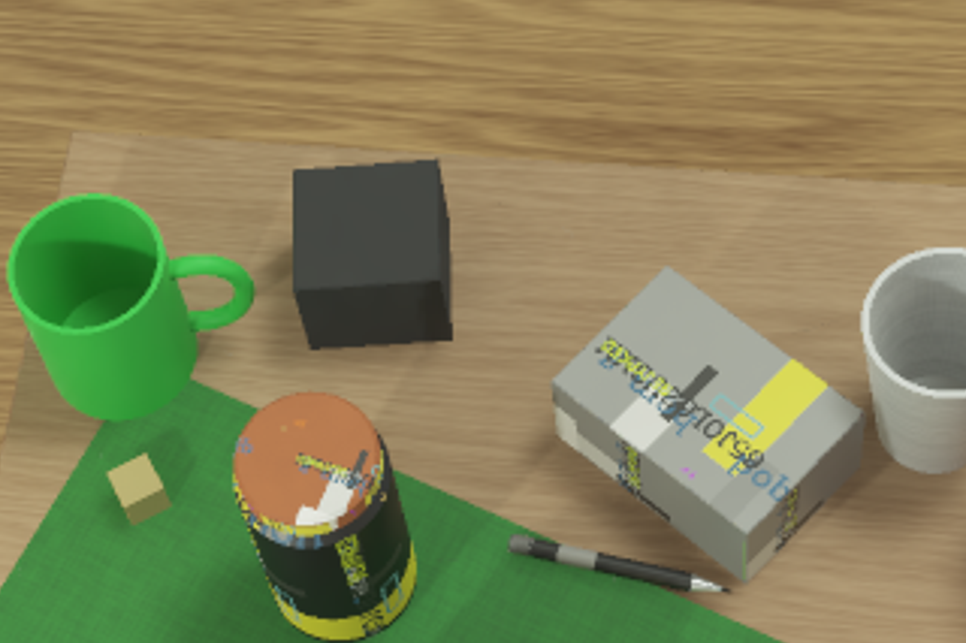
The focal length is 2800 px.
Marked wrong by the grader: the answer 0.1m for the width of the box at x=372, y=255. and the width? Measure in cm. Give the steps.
Distance from the camera ≈ 135.2 cm
Edge pixels: (295, 259), (448, 249)
Span in pixels = √((448 − 295)² + (259 − 249)²) = 153 px
Physical span = distance from the camera × span in pixels / focal length = 135.2 × 153 / 2800 = 7.4 cm
